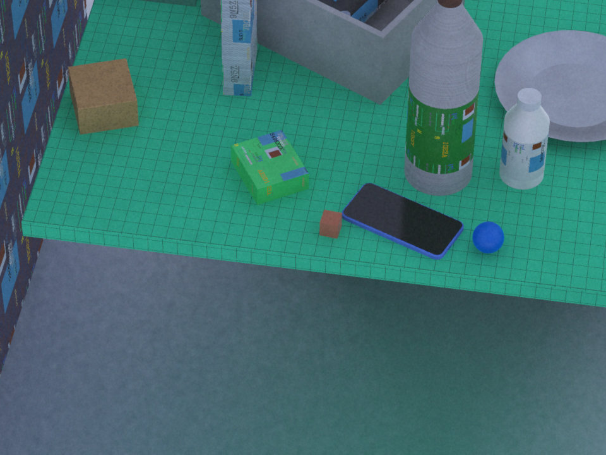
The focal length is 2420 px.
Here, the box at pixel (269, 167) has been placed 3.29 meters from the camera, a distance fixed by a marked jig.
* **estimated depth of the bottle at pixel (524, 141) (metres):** 3.24
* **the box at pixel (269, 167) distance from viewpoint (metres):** 3.29
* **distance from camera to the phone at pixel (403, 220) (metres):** 3.26
